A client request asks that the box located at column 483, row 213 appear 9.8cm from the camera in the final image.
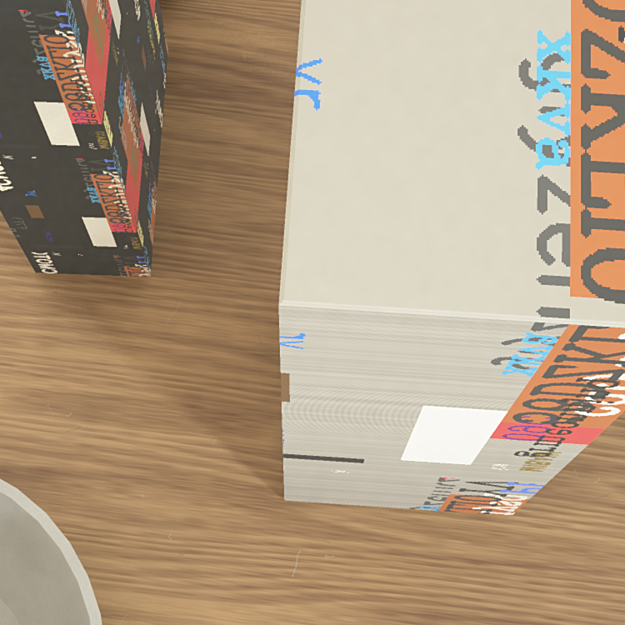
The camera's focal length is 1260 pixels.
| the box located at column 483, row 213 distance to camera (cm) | 21 |
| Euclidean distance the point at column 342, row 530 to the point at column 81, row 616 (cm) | 8.4 |
